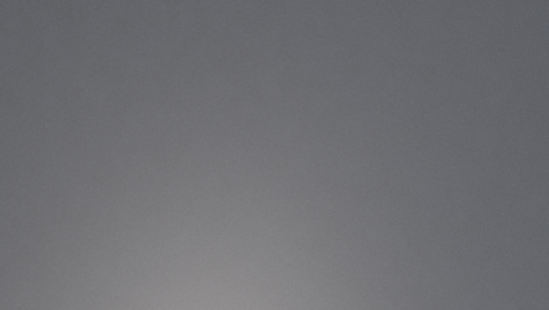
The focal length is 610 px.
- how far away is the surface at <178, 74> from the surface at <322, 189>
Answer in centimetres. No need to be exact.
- Approximately 9 cm.
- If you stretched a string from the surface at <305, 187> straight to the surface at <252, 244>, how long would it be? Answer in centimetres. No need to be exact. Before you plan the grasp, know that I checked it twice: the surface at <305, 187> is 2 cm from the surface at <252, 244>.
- 2 cm.
